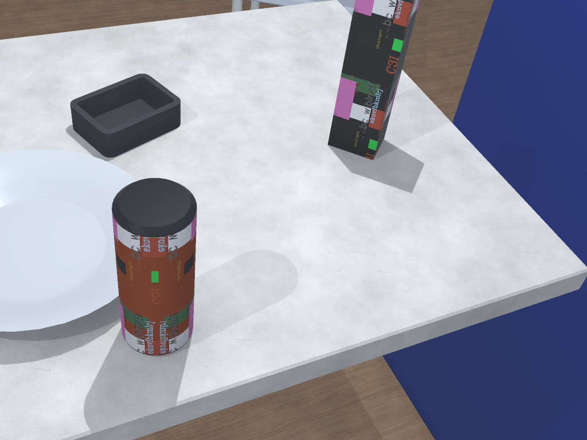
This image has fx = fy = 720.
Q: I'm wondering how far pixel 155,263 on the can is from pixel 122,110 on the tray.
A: 31.8 cm
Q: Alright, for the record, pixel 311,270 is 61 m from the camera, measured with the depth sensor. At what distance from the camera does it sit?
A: I think there's been a mix-up: it looks like 61 cm, not 61 m.
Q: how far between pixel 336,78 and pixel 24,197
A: 37.2 cm
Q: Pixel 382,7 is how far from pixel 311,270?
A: 23.2 cm
